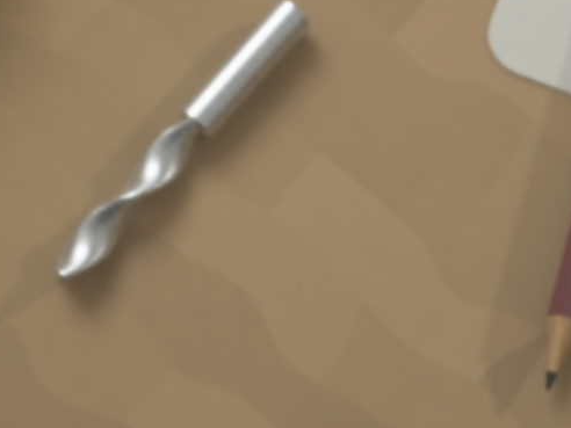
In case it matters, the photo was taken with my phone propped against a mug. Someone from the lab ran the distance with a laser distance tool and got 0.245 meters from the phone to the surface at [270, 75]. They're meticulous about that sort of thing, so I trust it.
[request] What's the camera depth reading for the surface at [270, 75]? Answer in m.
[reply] 0.245
